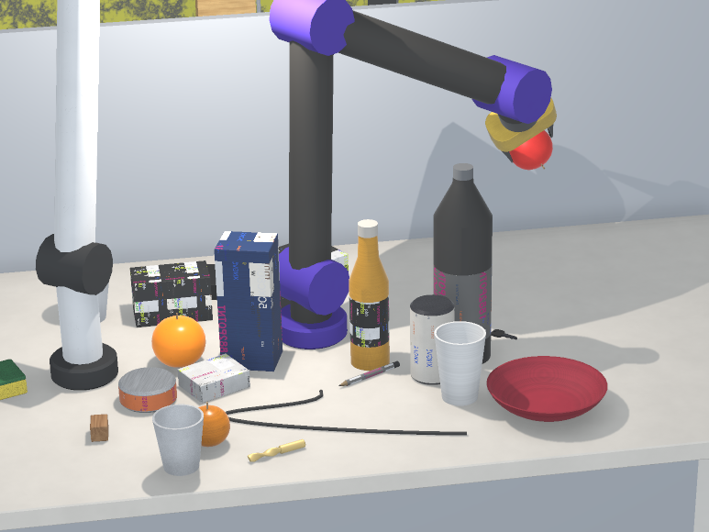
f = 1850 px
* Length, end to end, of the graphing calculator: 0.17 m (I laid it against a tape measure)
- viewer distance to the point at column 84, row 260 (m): 2.7
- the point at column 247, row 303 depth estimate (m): 2.8
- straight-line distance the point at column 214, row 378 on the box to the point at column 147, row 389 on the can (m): 0.1
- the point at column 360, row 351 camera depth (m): 2.8
